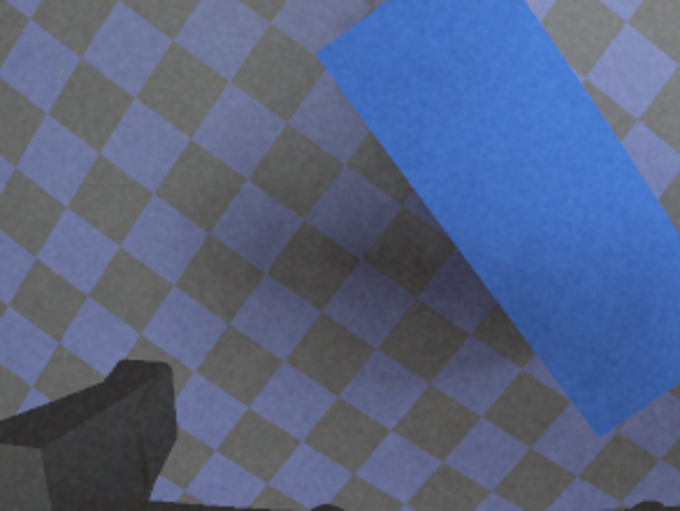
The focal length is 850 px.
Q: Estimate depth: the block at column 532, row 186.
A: 207 millimetres
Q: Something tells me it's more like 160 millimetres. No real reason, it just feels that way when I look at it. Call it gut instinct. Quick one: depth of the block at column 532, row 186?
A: 207 millimetres
